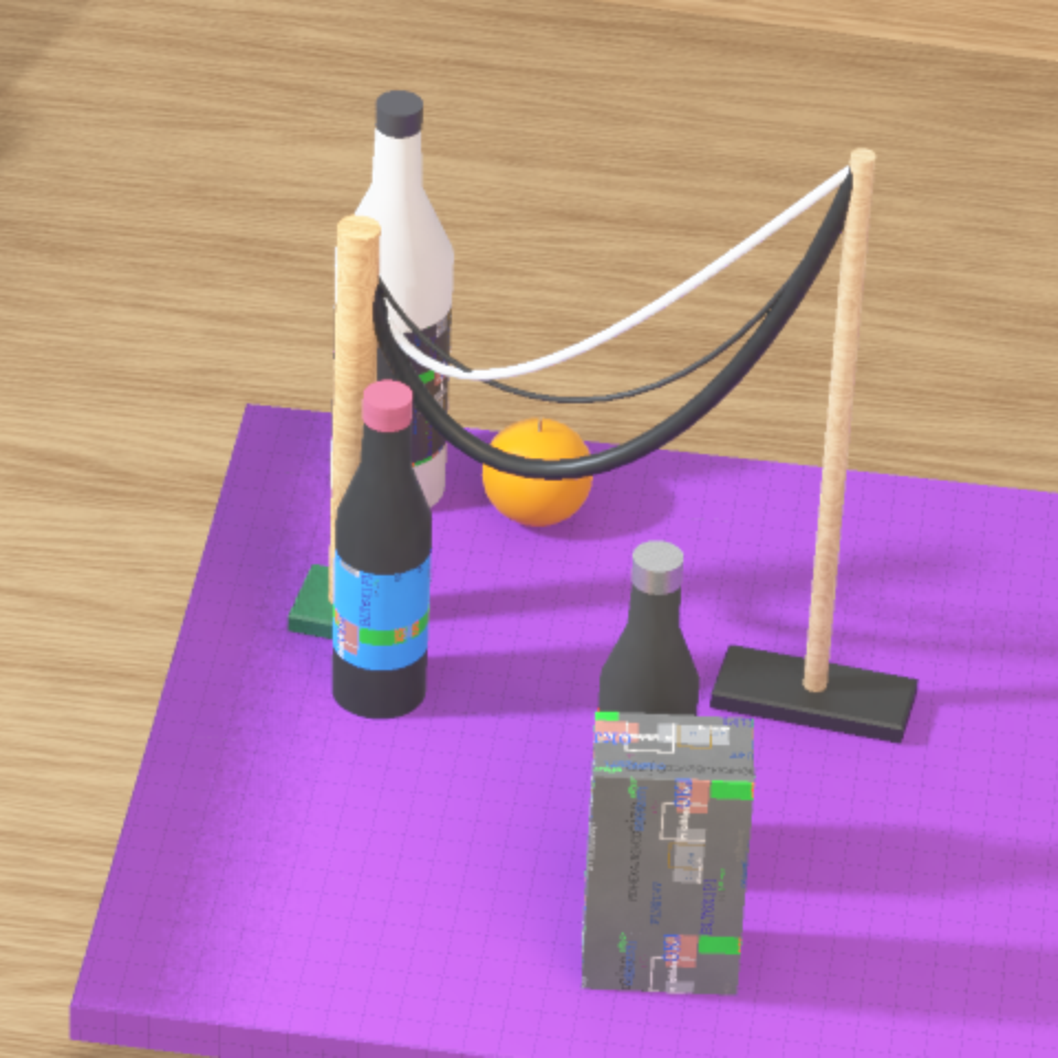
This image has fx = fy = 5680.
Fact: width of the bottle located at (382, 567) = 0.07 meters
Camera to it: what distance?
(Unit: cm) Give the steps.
Physical span = 7.0 cm (from the question)
Opposite edges: (337, 549), (431, 552)
Span in the image = sqrt((431 - 337)**2 + (552 - 549)**2) = 94 px
Depth = focal length * physical span / span in the image = 5680 * 7.0 / 94 = 423.0 cm
